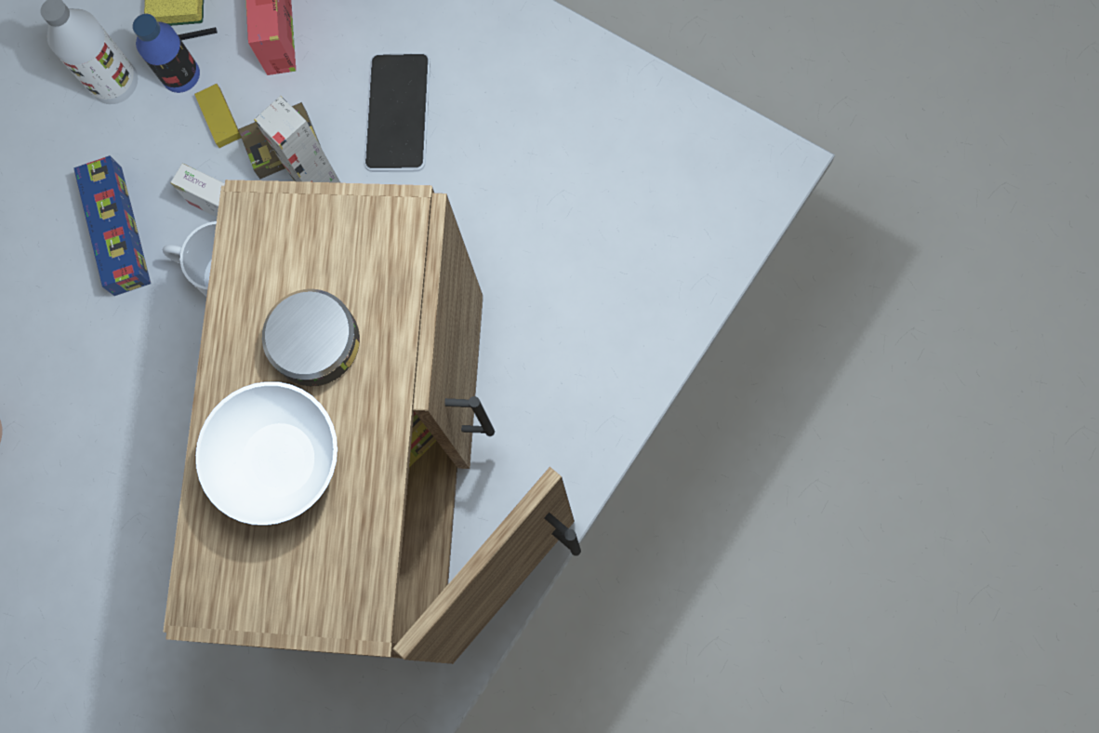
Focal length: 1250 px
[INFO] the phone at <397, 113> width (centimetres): 8
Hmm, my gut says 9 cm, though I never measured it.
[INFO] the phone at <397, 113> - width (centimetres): 8
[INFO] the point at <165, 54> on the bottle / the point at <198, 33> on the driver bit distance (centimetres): 11
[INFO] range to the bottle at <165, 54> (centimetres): 153
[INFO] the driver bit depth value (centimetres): 162
